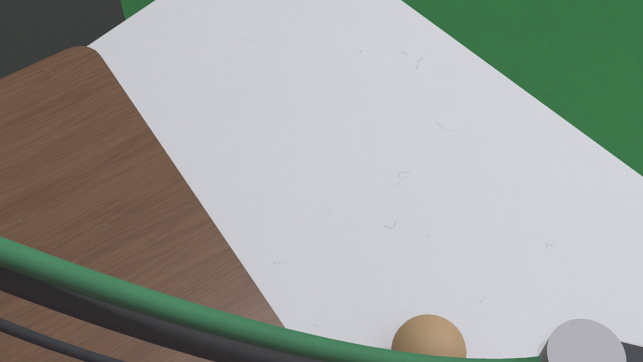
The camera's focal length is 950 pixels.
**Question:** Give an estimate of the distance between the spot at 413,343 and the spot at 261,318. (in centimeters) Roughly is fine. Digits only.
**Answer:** 9

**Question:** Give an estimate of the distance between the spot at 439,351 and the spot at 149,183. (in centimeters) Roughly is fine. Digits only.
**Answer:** 21

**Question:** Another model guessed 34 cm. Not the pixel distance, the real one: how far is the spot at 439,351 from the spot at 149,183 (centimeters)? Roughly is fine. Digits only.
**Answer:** 21

